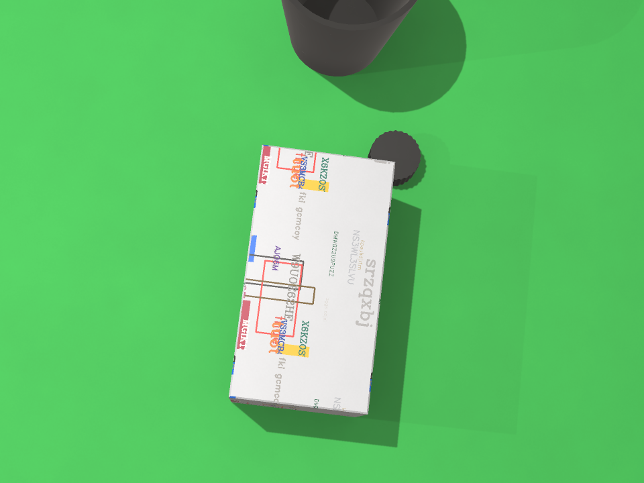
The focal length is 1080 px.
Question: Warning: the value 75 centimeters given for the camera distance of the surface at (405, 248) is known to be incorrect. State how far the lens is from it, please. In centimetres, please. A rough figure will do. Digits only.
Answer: 60

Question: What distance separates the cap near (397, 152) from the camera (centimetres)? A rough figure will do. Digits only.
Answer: 59

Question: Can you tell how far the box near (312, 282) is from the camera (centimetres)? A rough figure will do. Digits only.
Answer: 52

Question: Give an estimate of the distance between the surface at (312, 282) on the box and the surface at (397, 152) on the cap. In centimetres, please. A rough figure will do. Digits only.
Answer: 11

